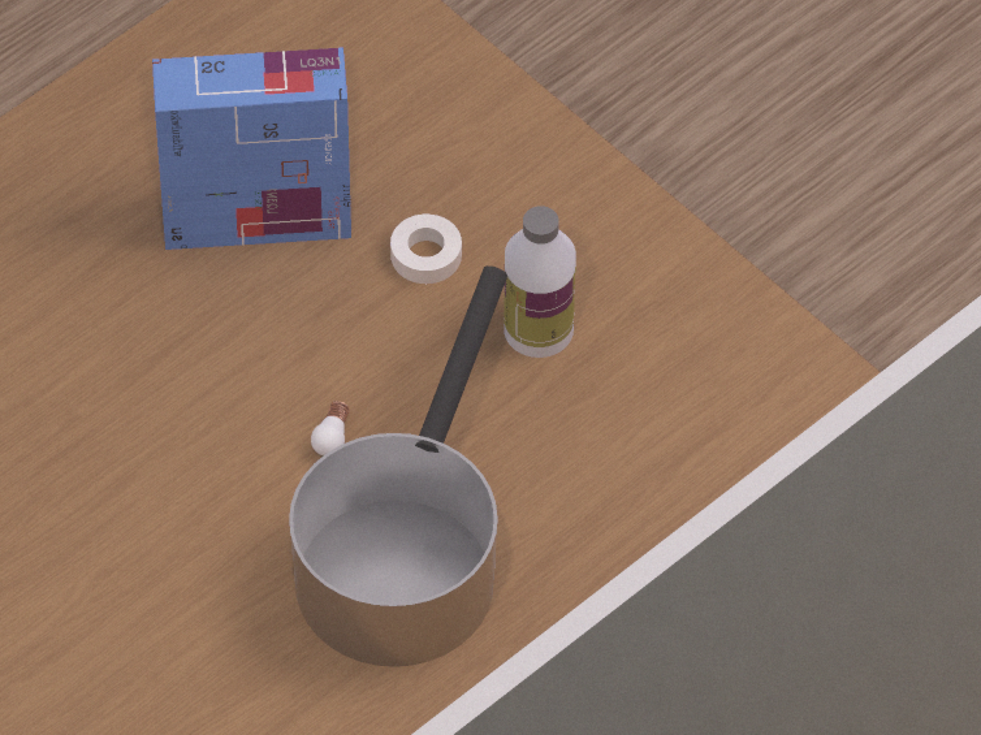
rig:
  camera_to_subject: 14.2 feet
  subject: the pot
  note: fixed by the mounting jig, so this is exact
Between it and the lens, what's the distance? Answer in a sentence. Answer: The depth of the pot is 14.2 feet.
